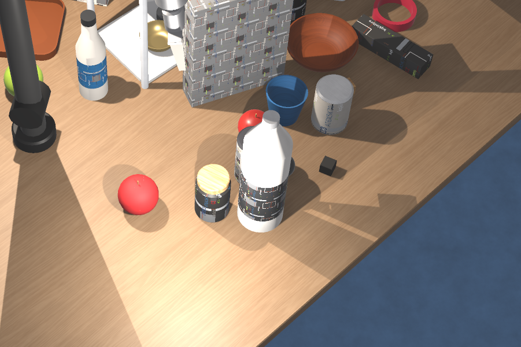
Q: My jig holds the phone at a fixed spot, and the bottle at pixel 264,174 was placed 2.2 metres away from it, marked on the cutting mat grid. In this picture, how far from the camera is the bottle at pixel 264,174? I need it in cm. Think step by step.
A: Distance from the camera ~ 220.0 cm (as stated)
There's nothing to calculate: the depth is 220.0 cm.
